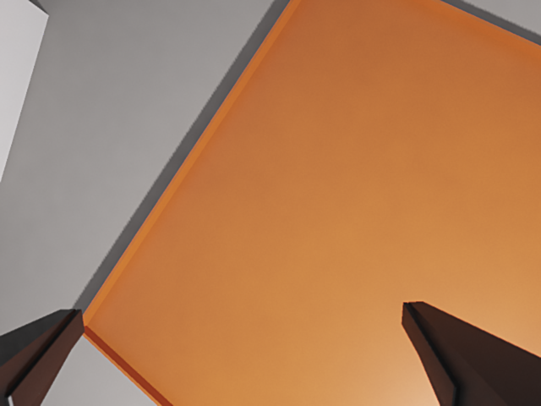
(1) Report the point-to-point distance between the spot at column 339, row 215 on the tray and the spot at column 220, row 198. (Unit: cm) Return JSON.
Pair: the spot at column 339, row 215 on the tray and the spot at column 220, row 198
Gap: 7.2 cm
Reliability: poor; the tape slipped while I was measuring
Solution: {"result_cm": 7.9}
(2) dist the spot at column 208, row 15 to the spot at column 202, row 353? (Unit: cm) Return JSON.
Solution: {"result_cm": 23.3}
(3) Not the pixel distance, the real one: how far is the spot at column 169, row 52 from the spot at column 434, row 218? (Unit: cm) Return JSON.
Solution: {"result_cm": 21.5}
